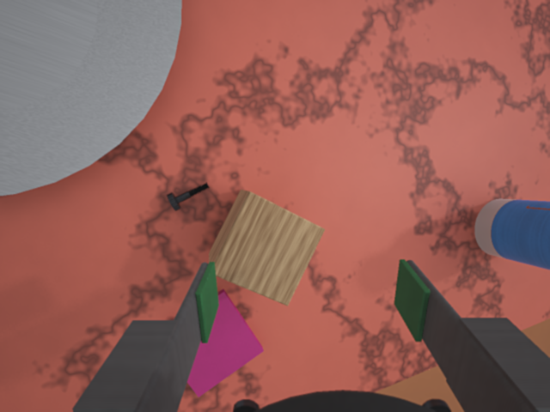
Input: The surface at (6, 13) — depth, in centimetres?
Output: 16.9 cm
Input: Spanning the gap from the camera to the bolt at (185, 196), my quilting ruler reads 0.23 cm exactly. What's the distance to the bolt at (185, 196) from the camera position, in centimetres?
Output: It looks closer to 19.3 cm, so I'd double-check that 0.23 cm.
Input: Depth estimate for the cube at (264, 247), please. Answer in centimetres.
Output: 16.5 cm
